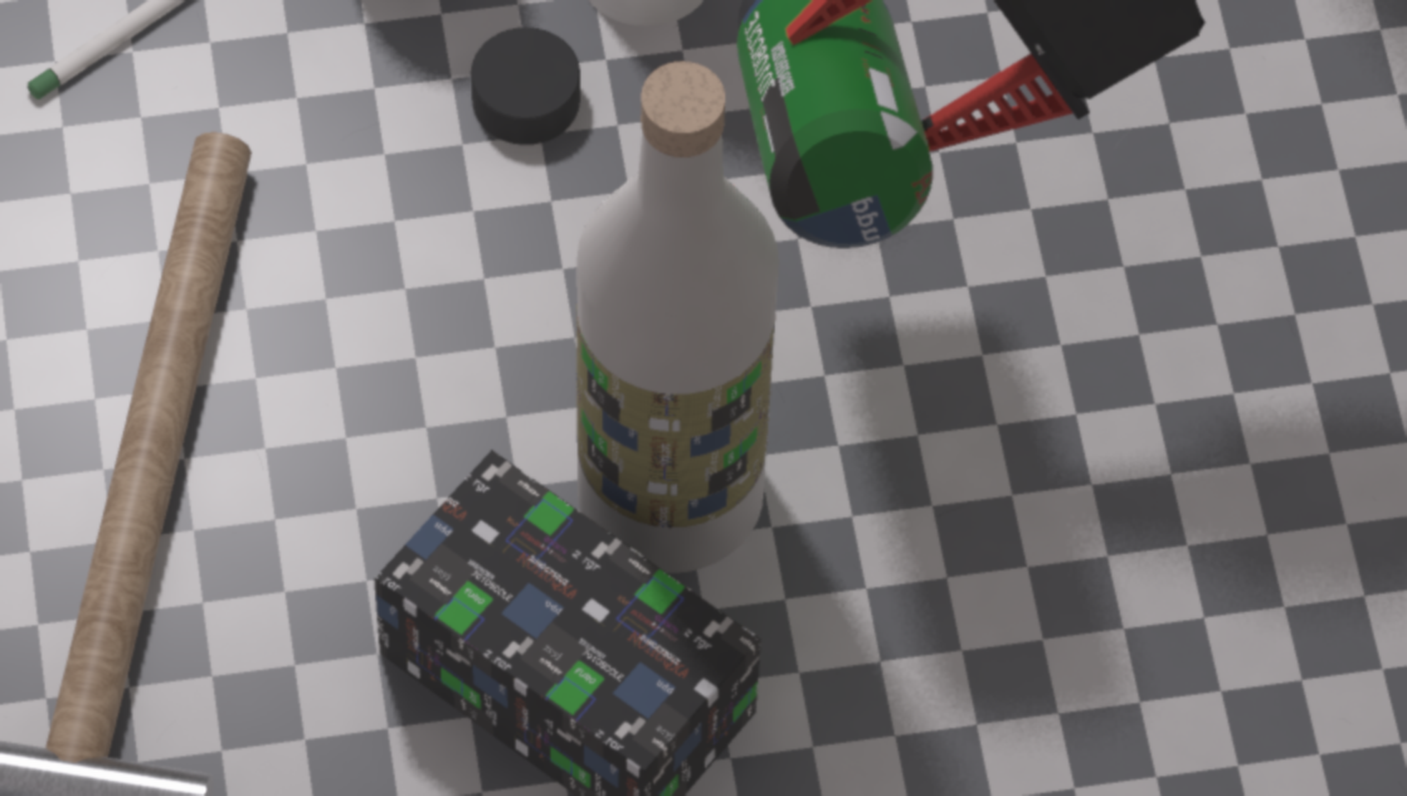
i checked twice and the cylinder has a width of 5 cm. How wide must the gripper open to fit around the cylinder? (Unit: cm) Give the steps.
Real size = 5.0 cm (your figure)
So the width is 5.0 cm.
